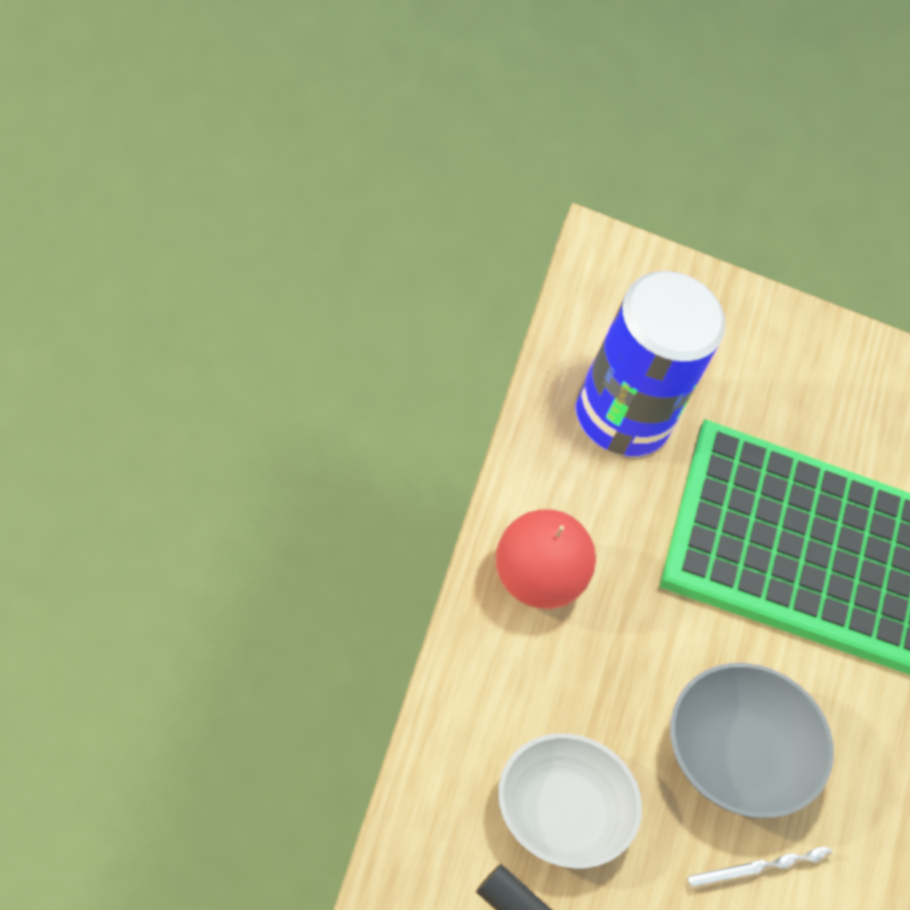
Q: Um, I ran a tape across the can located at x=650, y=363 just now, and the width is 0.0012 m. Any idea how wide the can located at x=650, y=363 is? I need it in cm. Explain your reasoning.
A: 0.0012 m can't be right, so I'll go by the picture.
Depth ≈ 175.2 cm
Opposite edges: (603, 341), (695, 387)
Apparent size = √((695 - 603)² + (387 - 341)²) = 103 px
Focal length ≈ 2810 px
True size = depth · apparent size / focal length = 175.2 · 103 / 2810 = 6.4 cm
